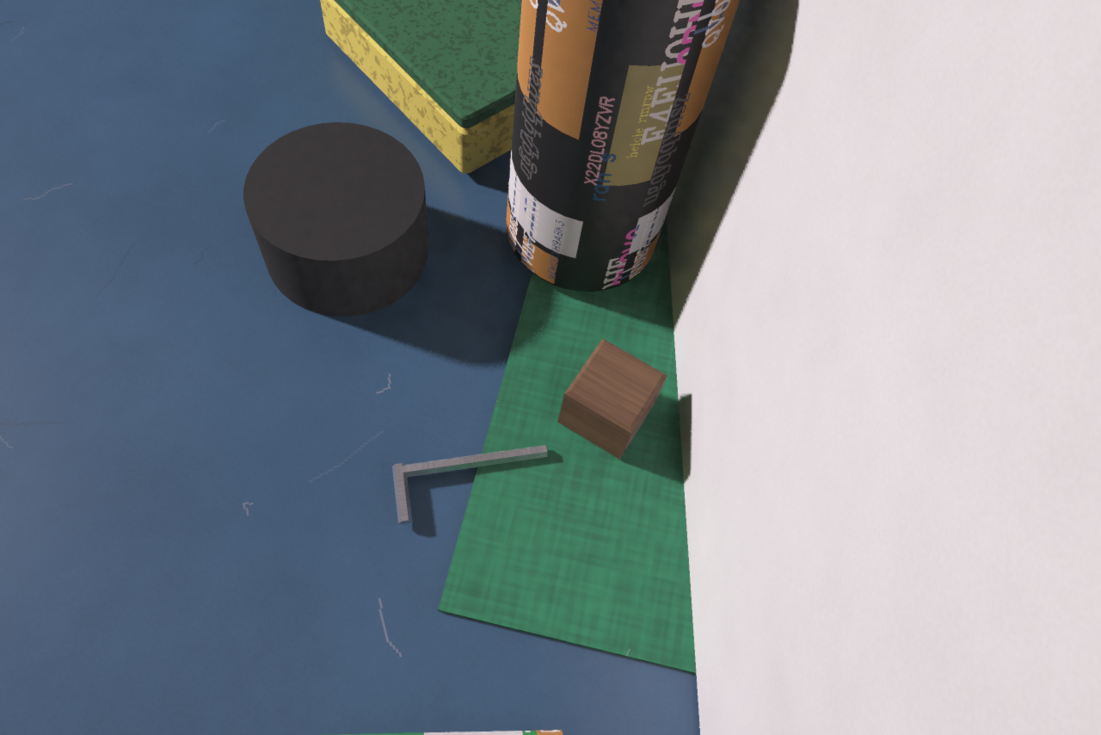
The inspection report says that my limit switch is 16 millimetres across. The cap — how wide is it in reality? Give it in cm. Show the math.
Depth ≈ 24.7 cm
Endpoints: (252, 227), (426, 211)
Size in the image = √((426 - 252)² + (227 - 211)²) = 175 px
Focal length ≈ 820 px
Actual size = depth · size in the image / focal length = 24.7 · 175 / 820 = 5.3 cm
